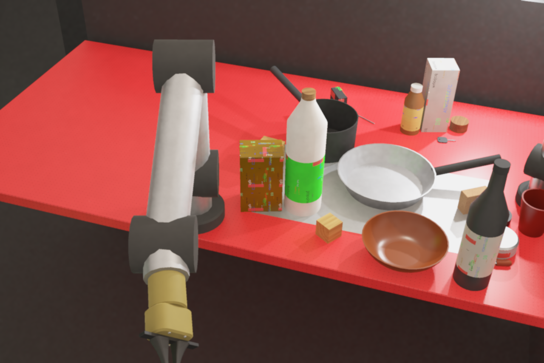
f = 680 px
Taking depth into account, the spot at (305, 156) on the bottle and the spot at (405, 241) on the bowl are 0.3 metres apart.
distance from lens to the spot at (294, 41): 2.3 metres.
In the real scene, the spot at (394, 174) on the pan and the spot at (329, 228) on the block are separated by 0.3 metres, point to point.
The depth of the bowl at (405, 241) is 1.7 metres.
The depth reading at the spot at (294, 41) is 2.3 metres.
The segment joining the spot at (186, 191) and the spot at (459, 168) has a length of 0.8 metres.
